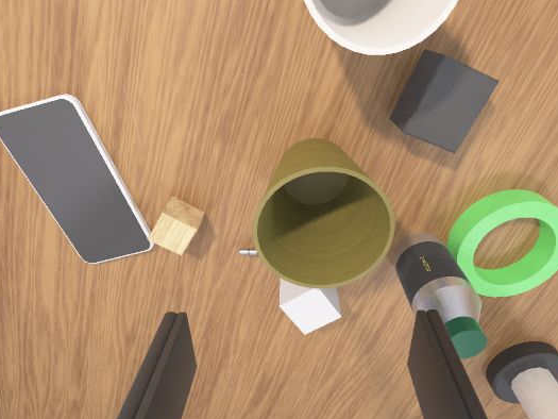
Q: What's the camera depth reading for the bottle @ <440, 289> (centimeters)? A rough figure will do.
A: Estimated at 27 cm.
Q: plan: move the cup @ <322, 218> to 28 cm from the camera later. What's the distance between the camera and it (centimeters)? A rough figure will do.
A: I'd say 30 cm.
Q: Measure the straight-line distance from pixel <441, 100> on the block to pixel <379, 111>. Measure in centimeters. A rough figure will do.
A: Around 5 cm, point to point.
